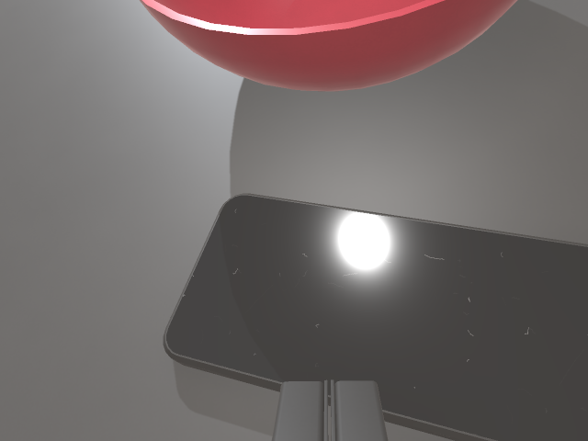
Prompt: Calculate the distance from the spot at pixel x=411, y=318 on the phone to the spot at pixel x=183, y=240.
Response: 97 mm

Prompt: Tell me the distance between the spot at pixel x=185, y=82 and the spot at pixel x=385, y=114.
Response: 106 mm

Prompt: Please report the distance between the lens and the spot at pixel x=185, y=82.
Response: 252 mm

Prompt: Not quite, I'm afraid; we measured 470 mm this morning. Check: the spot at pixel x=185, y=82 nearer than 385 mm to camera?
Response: No

